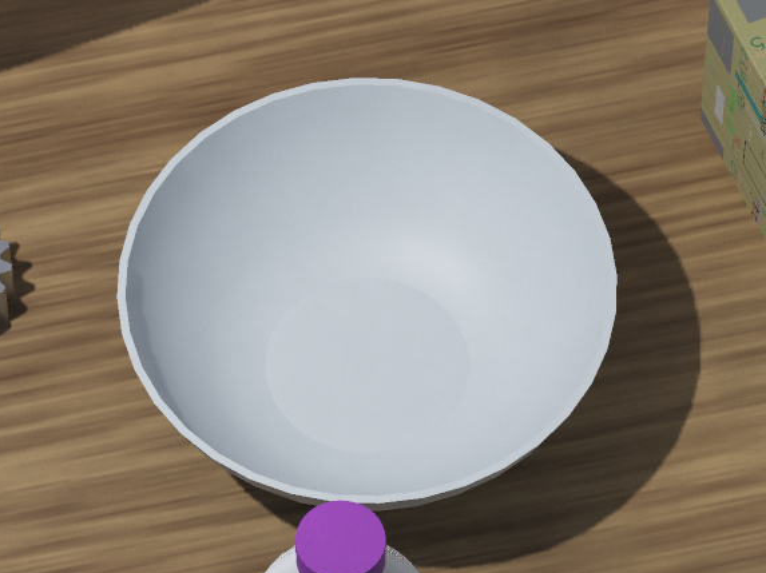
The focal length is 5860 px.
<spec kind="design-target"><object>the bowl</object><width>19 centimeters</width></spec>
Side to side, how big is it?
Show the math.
Depth ≈ 213.4 cm
Edges: (199, 449), (533, 133)
Size in the image = sqrt((533 - 199)^2 + (449 - 133)^2) = 460 px
Actual size = depth * size in the image / focal length = 213.4 * 460 / 5860 = 16.8 cm
